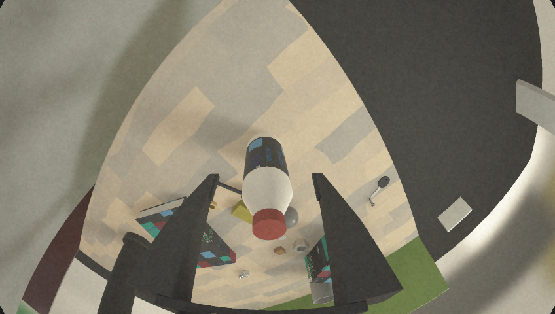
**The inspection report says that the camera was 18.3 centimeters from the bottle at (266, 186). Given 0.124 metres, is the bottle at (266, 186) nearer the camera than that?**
no

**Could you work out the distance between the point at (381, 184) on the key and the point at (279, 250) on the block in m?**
0.267 metres

